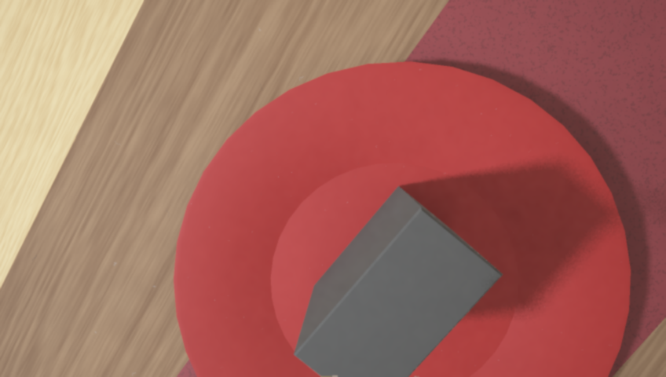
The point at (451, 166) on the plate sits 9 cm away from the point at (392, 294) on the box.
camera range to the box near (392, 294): 13.8 cm
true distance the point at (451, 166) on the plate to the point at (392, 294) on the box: 9 cm
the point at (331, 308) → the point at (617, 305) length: 15.1 cm
